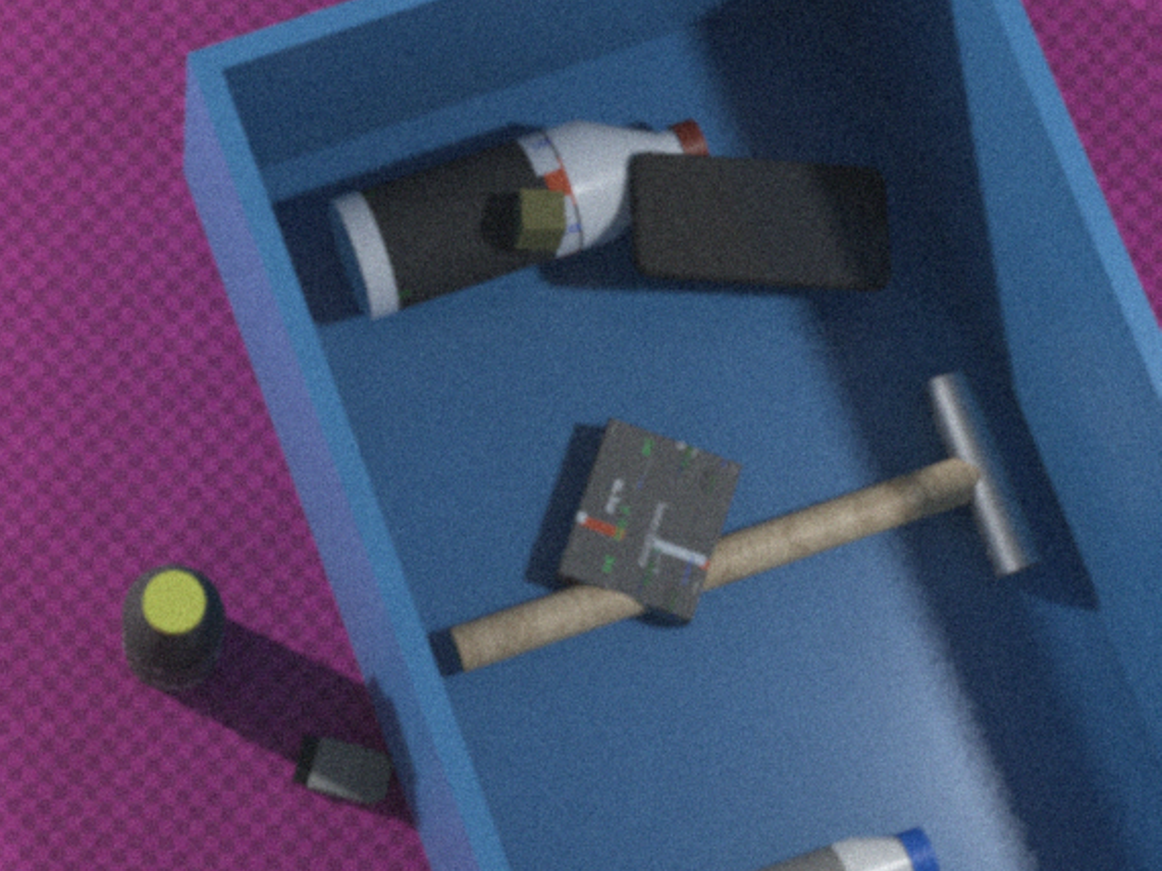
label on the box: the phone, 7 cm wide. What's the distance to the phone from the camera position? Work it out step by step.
True span = 7.0 cm (your figure)
Edges: (755, 284), (763, 160)
Apparent span = √((763 − 755)² + (284 − 160)²) = 124 px
Focal length ≈ 3400 px
Distance from the camera = focal length × true span ÷ apparent span = 3400 × 7.0 ÷ 124 = 191.9 cm
